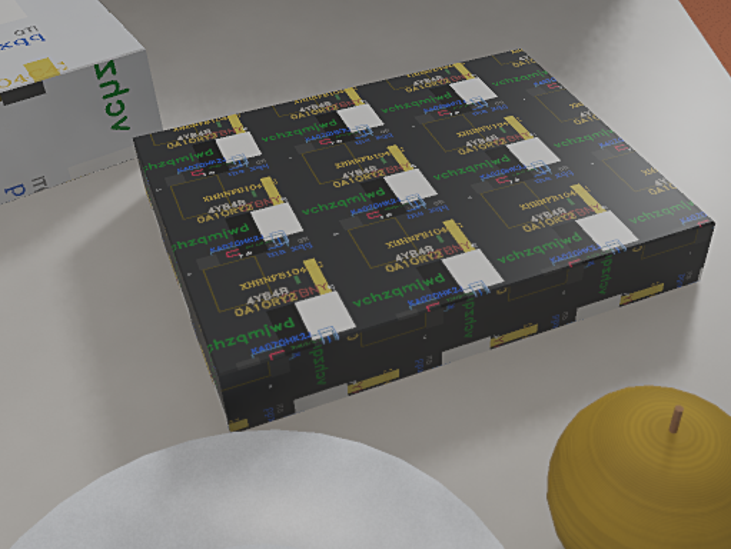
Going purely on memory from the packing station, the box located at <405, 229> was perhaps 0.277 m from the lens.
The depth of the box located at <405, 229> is 0.395 m.
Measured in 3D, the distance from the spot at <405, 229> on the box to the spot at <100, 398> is 0.146 m.
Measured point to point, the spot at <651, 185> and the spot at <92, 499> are 0.271 m apart.
